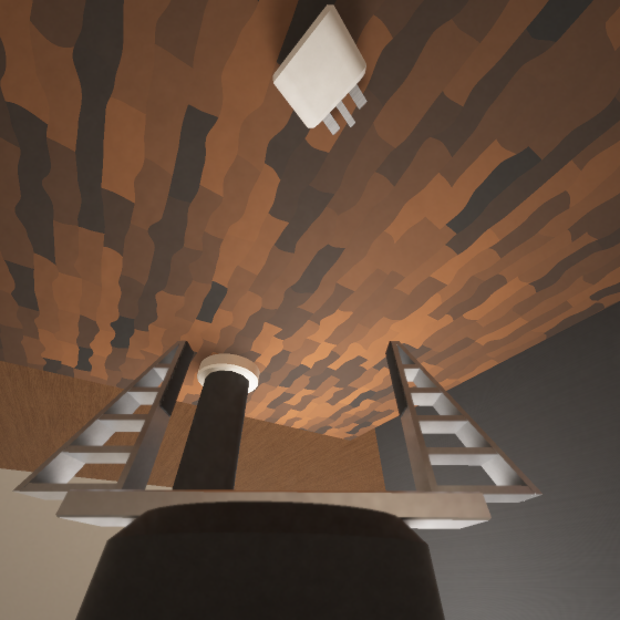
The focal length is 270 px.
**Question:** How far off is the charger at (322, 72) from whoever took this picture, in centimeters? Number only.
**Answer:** 14.7

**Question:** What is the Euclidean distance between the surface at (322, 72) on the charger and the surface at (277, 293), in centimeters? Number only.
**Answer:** 20.1

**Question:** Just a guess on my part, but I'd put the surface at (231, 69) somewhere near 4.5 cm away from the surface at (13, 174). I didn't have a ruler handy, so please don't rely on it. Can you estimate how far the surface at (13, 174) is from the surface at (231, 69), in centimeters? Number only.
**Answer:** 19.6

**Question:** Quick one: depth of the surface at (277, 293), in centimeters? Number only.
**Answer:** 30.8

